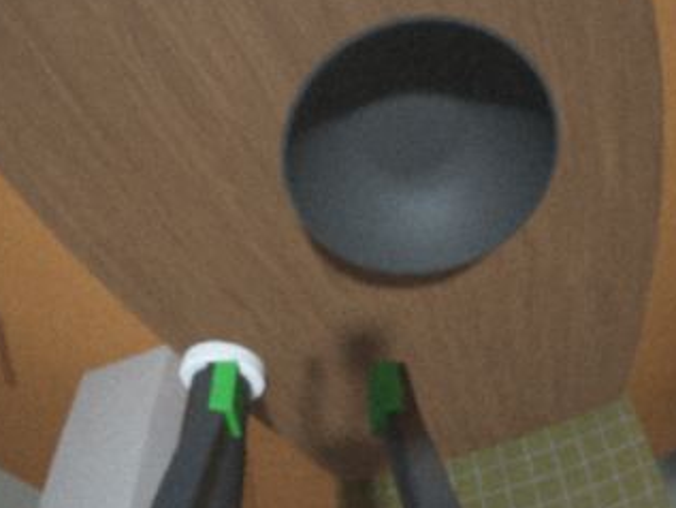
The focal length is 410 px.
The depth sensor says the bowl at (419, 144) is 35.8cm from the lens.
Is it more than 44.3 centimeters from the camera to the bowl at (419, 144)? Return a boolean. False
